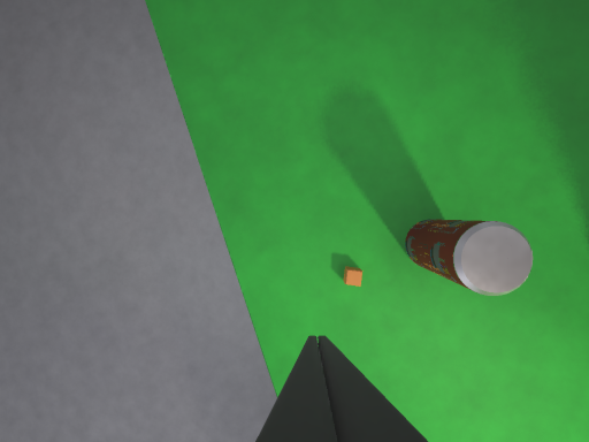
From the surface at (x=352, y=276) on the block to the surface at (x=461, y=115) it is 26cm.
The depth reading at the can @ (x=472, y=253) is 21.1cm.
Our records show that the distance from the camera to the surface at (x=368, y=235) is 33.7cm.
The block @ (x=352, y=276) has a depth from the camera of 32cm.
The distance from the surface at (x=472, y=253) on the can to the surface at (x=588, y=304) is 26.6cm.
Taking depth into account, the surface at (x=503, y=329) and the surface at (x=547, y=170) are 21.8cm apart.
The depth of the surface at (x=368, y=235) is 33.7cm.
